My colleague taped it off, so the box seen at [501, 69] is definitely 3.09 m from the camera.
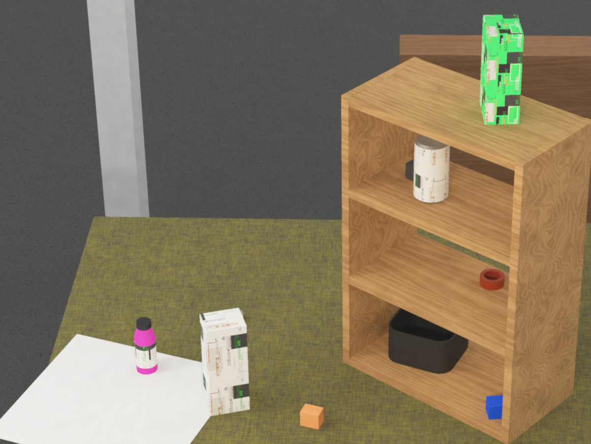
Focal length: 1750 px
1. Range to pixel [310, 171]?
5.76 m
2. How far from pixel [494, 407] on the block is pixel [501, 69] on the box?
0.67 m
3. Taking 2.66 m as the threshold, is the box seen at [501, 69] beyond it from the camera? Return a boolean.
True
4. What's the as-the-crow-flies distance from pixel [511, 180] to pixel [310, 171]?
0.93 m
